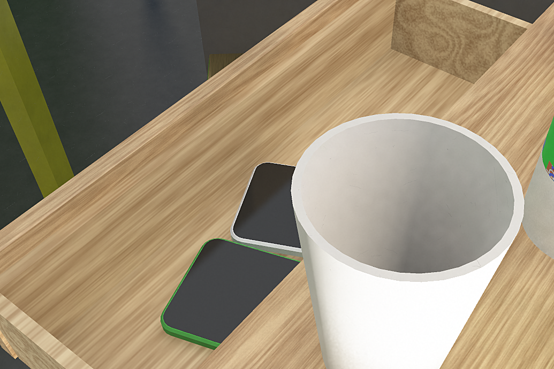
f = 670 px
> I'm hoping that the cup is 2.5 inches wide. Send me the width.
2.7 inches or so.
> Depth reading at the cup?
I'd estimate 10.4 inches.
